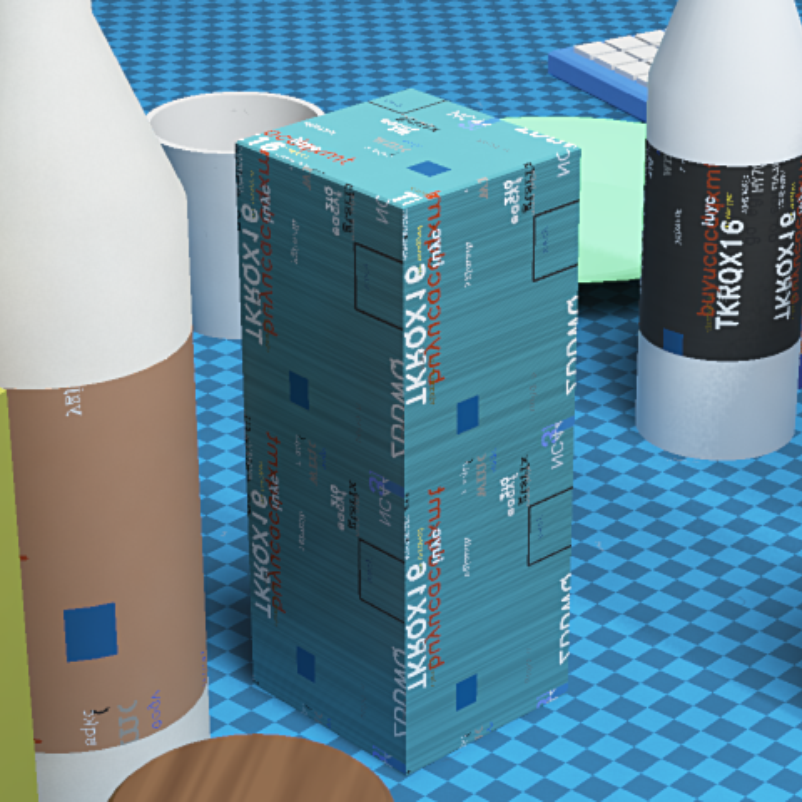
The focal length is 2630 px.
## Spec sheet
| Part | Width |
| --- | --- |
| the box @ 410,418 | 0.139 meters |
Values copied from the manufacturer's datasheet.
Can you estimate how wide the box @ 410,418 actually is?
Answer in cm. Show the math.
Physical size = 13.9 cm (from the question)
There's nothing to calculate: the width is 13.9 cm.
